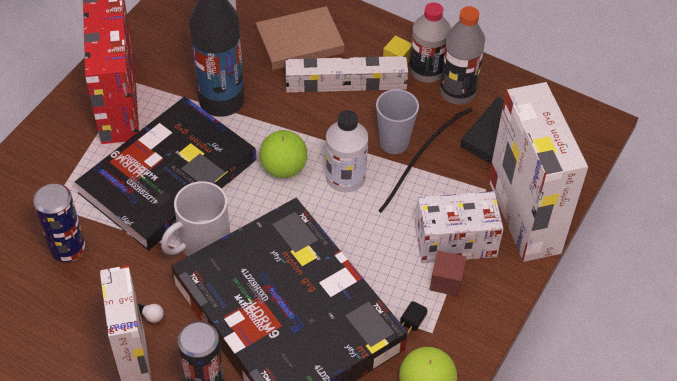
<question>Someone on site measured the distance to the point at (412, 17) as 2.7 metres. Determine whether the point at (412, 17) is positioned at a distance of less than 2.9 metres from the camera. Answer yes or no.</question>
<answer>Yes.</answer>
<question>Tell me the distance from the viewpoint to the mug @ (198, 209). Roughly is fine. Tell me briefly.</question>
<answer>In camera coordinates, the mug @ (198, 209) has a depth of 1.6 metres.</answer>
